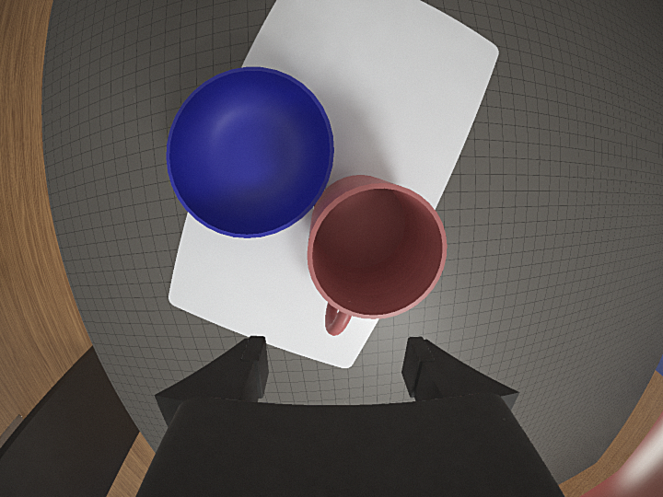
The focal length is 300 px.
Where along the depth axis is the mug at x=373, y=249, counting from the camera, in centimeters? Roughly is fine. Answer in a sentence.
The camera is separated from the mug at x=373, y=249 by 26 cm.
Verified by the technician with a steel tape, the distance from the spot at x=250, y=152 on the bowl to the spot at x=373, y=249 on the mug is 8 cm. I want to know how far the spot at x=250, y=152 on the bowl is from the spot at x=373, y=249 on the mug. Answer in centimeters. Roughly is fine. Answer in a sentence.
The vector from the spot at x=250, y=152 on the bowl to the spot at x=373, y=249 on the mug has a length of 8 cm.
